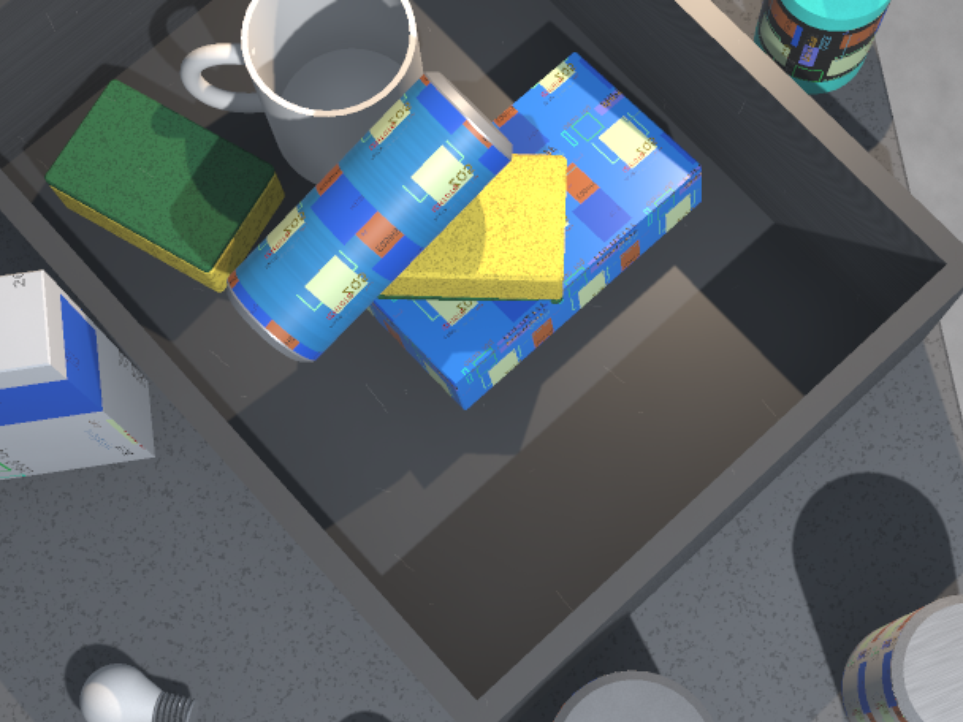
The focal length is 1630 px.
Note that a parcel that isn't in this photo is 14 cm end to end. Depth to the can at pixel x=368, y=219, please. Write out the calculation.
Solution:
Real size ≈ 13.3 cm
Opposite edges: (257, 331), (475, 108)
Size in the image = √((475 − 257)² + (331 − 108)²) = 312 px
Distance = focal length × real size ÷ size in the image = 1630 × 13.3 ÷ 312 = 69.5 cm
